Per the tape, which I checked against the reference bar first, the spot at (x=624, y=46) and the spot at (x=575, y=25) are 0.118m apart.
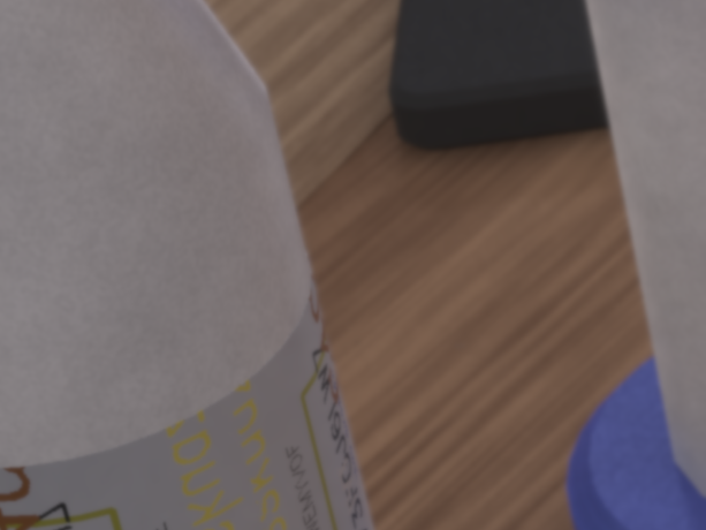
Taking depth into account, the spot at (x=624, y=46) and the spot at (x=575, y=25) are 0.118m apart.
